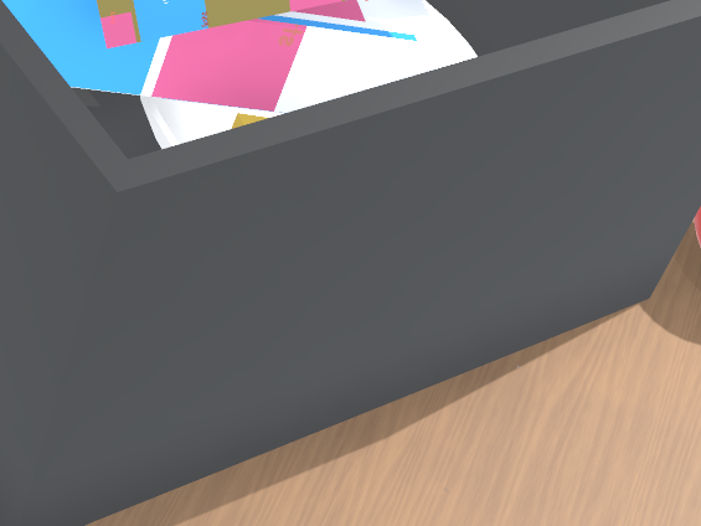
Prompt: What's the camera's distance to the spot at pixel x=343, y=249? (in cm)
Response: 71.7 cm

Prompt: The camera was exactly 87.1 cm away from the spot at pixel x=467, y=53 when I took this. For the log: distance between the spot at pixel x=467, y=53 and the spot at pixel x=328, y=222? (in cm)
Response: 19.3 cm

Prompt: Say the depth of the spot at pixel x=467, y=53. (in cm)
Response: 87.1 cm

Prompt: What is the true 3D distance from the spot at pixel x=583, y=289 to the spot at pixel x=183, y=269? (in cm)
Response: 23.6 cm

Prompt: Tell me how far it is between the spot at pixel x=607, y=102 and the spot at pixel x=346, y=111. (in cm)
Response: 12.5 cm

